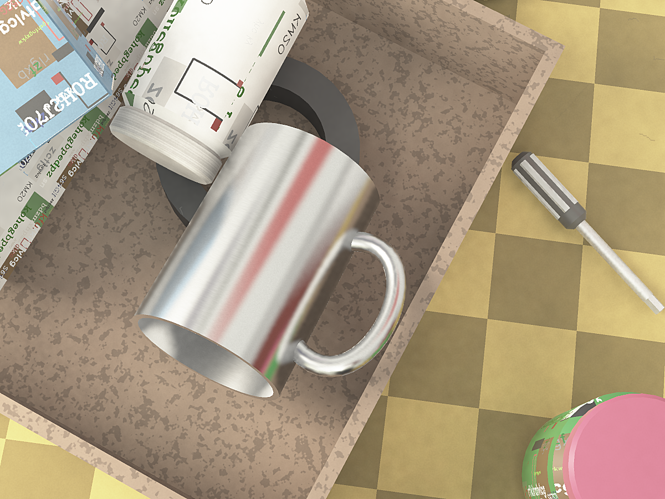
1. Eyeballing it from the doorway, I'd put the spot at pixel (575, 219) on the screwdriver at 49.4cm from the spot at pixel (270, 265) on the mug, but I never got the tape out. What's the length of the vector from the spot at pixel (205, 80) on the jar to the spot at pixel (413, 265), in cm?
Approx. 15.9cm.
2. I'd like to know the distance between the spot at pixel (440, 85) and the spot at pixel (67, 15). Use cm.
Approx. 22cm.
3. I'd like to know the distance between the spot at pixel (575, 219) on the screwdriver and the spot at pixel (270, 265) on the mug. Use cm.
Approx. 20cm.
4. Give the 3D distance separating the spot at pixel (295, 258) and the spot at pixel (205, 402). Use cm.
Approx. 12.7cm.
